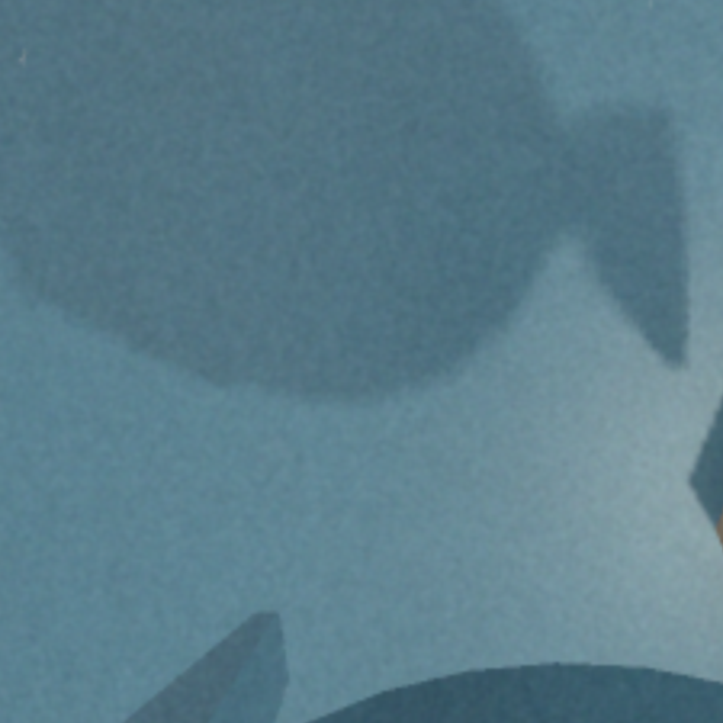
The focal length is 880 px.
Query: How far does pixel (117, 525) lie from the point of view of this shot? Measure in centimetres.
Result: 19.7 centimetres.
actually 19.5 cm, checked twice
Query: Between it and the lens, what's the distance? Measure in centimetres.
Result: 19.5 centimetres.
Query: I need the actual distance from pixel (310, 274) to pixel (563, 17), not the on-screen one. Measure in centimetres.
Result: 6.4 centimetres.
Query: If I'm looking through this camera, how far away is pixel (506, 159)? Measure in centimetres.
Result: 15.8 centimetres.
